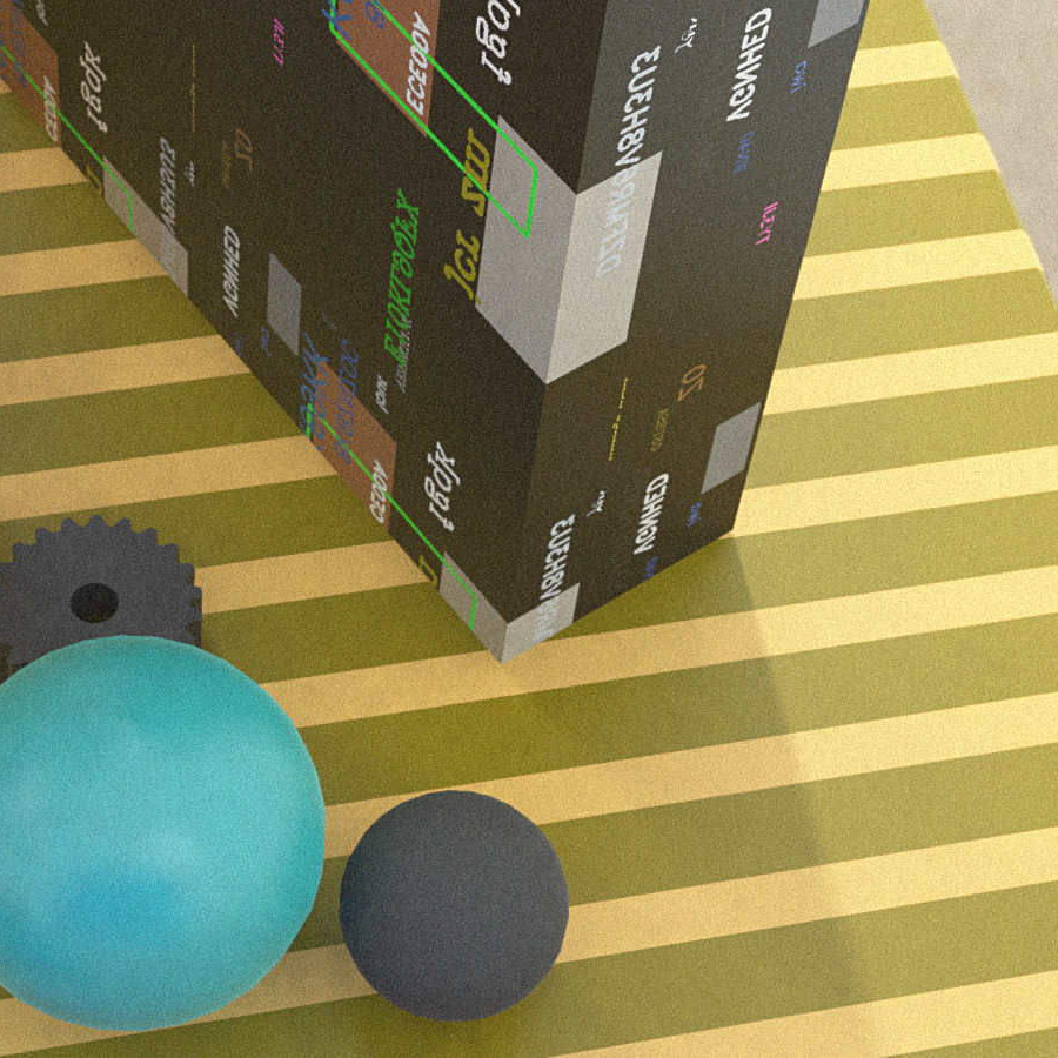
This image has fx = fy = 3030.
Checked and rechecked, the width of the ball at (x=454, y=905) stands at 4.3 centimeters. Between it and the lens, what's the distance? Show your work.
Actual size = 4.3 cm (from the question)
Edge pixels: (340, 905), (568, 905)
Apparent size = 568 - 340 = 228 px
Distance = focal length * actual size / apparent size = 3030 * 4.3 / 228 = 57.1 cm
